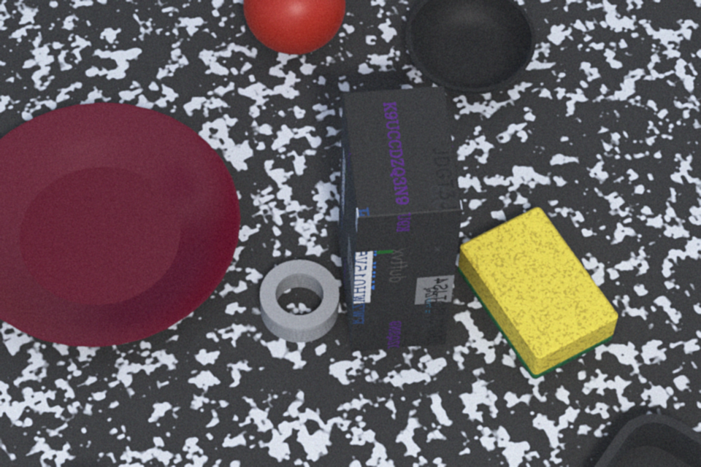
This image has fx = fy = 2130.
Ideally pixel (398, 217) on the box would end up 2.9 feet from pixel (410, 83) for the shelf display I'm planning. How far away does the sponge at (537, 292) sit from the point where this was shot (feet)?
4.6 feet
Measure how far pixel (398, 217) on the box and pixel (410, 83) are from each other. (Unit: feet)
0.9 feet
